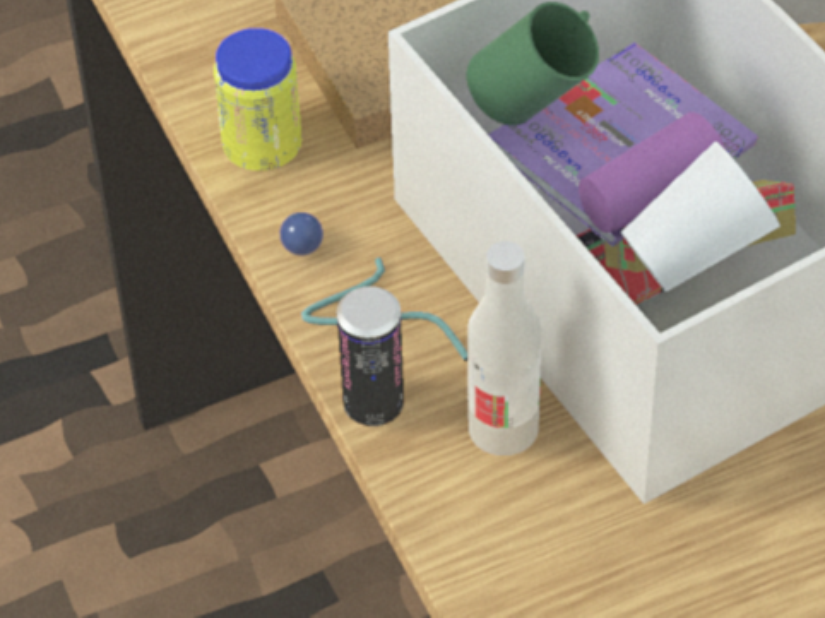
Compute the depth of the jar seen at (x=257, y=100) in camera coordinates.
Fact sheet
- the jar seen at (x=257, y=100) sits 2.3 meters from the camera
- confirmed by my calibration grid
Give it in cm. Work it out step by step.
Depth = 230.0 cm (from the question)
No estimate is needed, so the answer is 230.0 cm.
